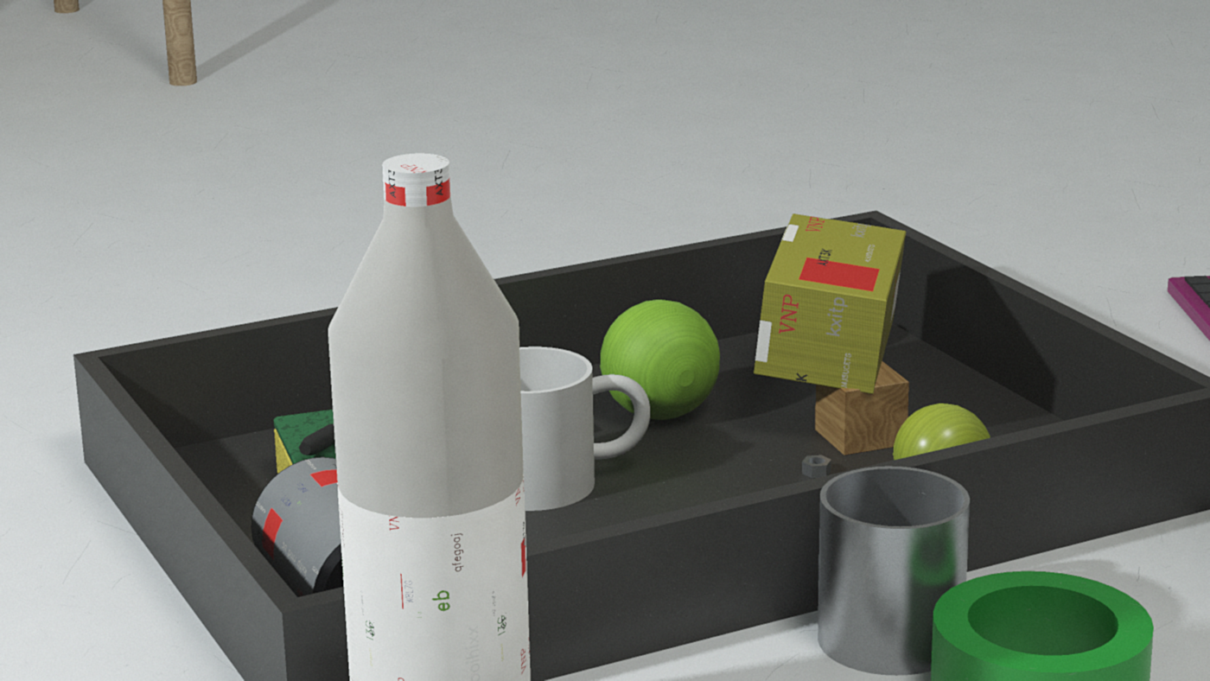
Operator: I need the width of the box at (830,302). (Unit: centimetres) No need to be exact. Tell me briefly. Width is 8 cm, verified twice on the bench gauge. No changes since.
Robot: From what you told me, 8 cm.
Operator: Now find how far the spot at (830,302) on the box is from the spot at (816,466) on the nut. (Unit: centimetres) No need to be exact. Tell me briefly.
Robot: Straight line: 10 cm.
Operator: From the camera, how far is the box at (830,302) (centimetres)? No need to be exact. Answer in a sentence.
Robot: The depth is 144 cm.
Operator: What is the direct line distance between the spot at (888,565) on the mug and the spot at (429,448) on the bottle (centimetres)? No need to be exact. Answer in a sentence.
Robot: It comes to 27 cm.
